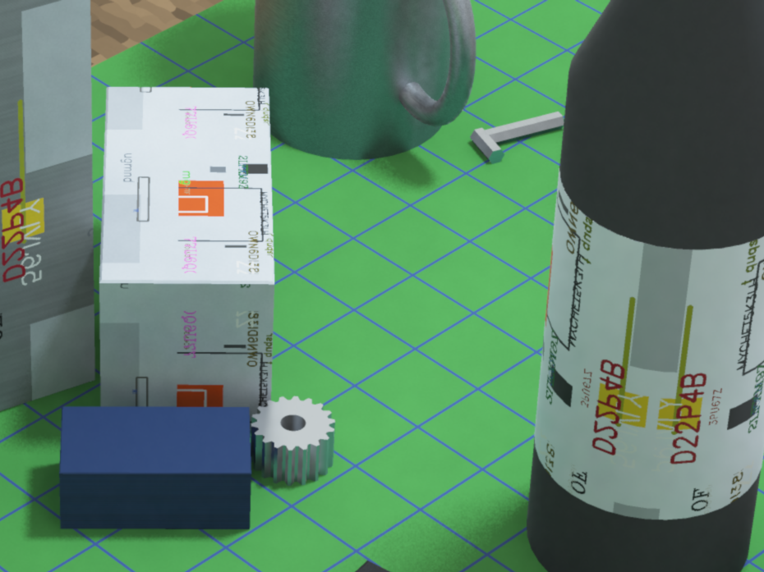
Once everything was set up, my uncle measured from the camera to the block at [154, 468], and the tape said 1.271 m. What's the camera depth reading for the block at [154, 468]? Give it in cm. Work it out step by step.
Distance = 127.1 cm (given)
There's nothing to calculate: the depth is 127.1 cm.
